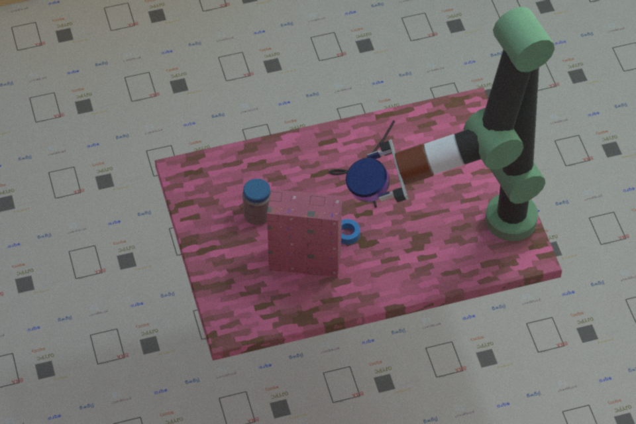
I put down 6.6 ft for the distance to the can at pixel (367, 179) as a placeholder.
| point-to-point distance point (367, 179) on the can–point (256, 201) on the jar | 1.3 ft |
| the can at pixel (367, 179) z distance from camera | 13.1 ft |
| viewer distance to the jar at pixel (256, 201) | 14.1 ft |
